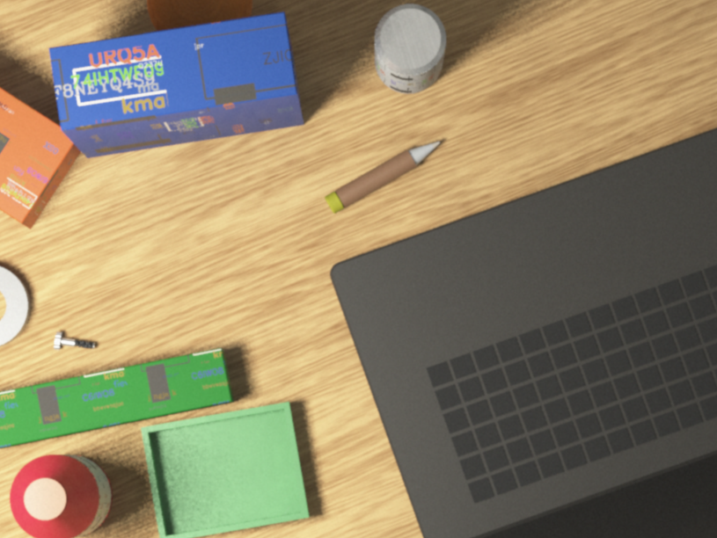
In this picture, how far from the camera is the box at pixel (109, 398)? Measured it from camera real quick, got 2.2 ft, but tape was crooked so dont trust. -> 8.3 ft
